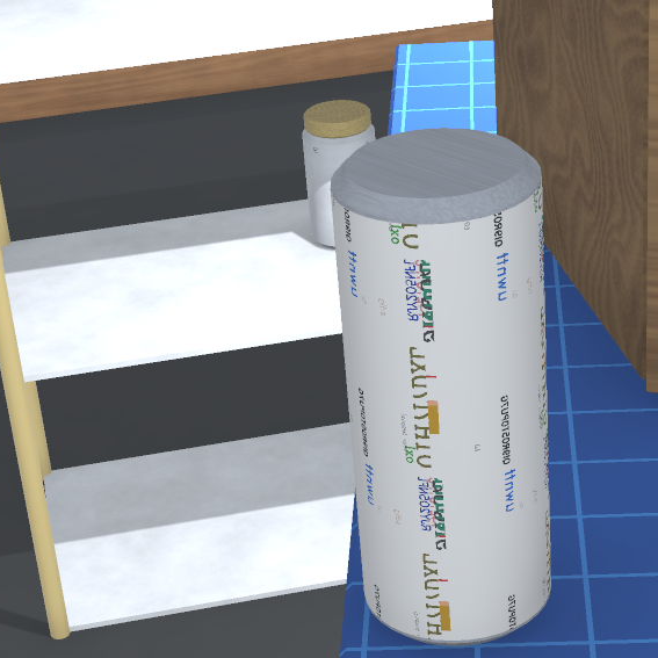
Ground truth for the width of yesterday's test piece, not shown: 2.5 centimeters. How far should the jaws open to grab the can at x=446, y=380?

5.2 centimeters

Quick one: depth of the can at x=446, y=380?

47.2 centimeters

